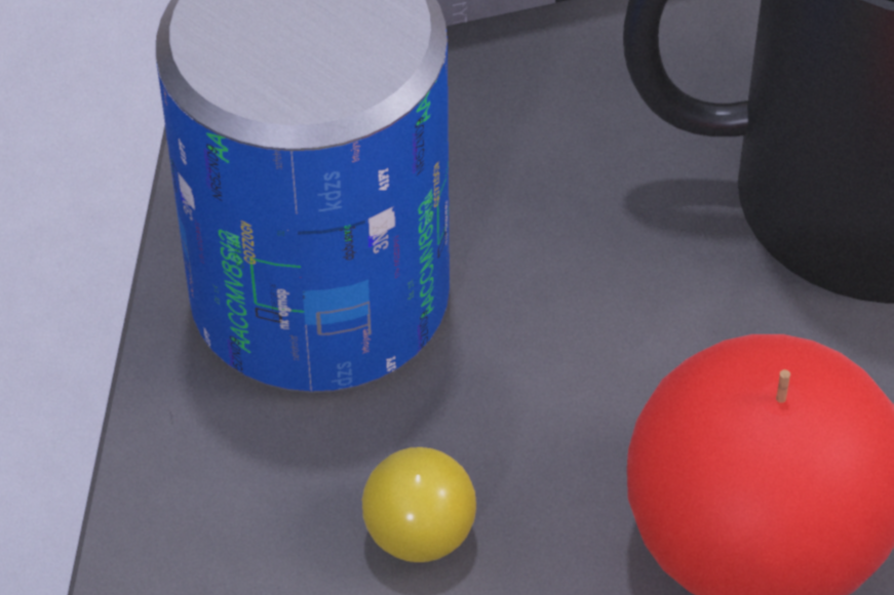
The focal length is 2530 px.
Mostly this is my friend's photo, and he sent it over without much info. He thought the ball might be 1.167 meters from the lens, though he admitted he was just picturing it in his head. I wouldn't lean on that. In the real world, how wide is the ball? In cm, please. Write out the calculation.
Distance from the camera ≈ 65.5 cm
Edge pixels: (362, 504), (475, 504)
Size in the image = 475 - 362 = 113 px
Real size = distance from the camera · size in the image / focal length = 65.5 · 113 / 2530 = 2.9 cm
